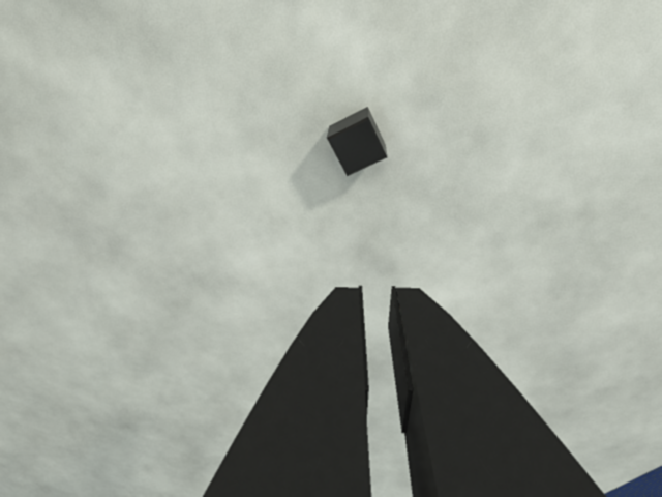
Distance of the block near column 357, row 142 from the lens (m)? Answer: 0.231
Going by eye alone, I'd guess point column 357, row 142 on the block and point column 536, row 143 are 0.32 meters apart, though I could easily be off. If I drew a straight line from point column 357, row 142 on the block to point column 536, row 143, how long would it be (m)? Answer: 0.11
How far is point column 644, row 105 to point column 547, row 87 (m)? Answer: 0.056
